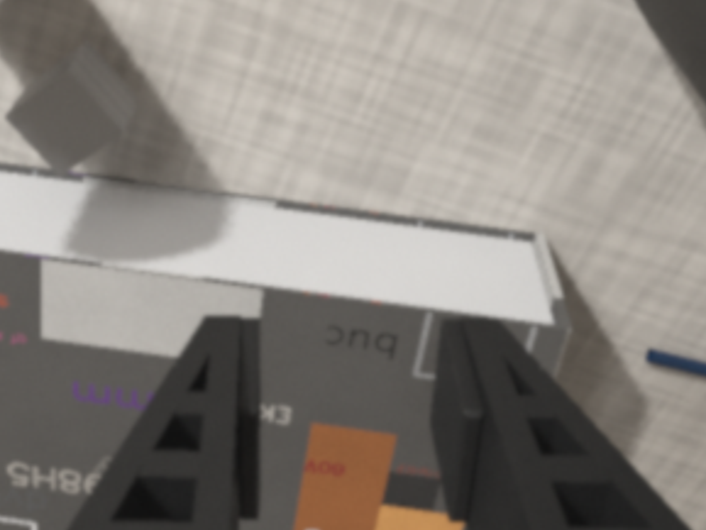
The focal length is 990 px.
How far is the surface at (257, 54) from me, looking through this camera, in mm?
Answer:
201mm
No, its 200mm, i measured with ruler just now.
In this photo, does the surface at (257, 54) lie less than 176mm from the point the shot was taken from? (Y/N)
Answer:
N
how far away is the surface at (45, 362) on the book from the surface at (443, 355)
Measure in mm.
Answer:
109mm
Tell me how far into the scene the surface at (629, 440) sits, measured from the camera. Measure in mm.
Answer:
257mm
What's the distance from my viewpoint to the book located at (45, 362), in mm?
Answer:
202mm
